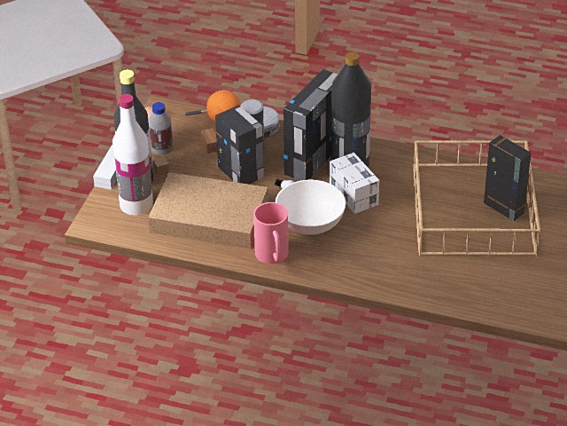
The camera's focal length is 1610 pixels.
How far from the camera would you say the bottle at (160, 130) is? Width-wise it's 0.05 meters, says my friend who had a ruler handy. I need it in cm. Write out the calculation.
Real size = 5.0 cm (your figure)
Edges: (149, 129), (171, 127)
Size in pixels = sqrt((171 - 149)**2 + (129 - 127)**2) = 22 px
Distance = focal length * real size / size in pixels = 1610 * 5.0 / 22 = 365.9 cm
